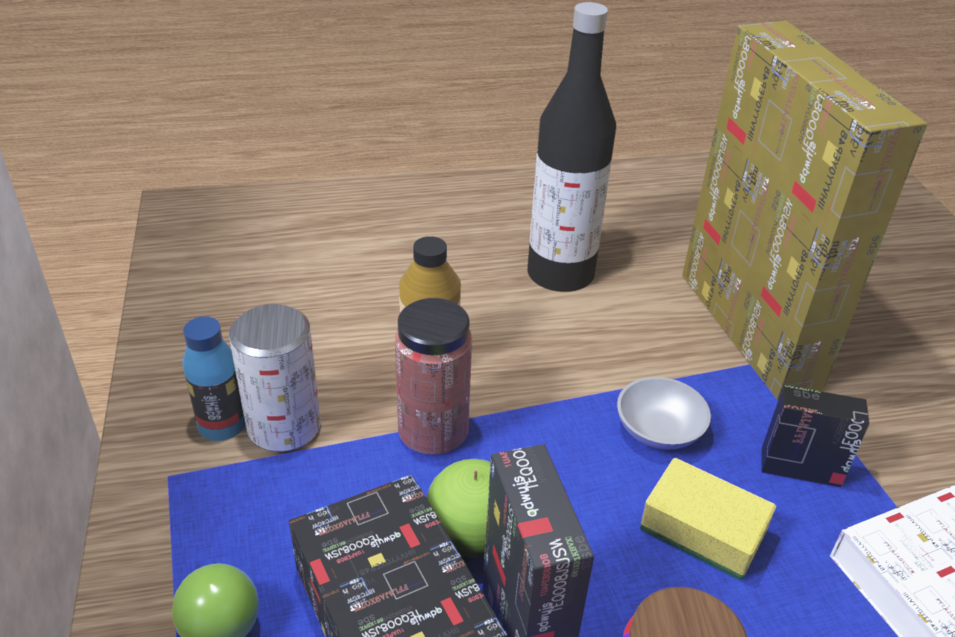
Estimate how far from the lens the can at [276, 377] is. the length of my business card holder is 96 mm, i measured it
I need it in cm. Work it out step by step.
Physical size ≈ 13.2 cm
Endpoints: (266, 304), (283, 451)
Size in the image = √((283 − 266)² + (451 − 304)²) = 148 px
Focal length ≈ 920 px
Distance from the camera = focal length × physical size ÷ size in the image = 920 × 13.2 ÷ 148 = 82.1 cm
